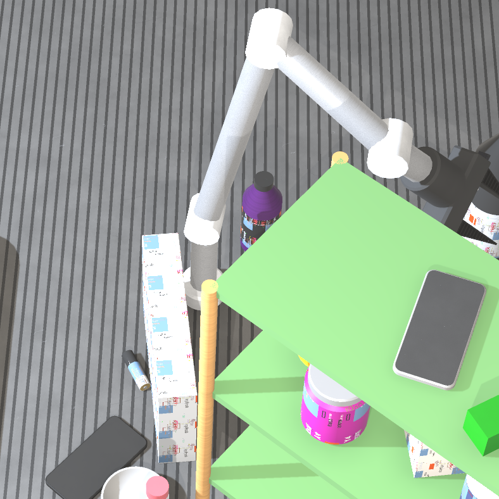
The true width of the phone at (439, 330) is 0.07 m.
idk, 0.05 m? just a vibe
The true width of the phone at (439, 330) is 0.07 m.
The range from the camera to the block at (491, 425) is 1.88 m.
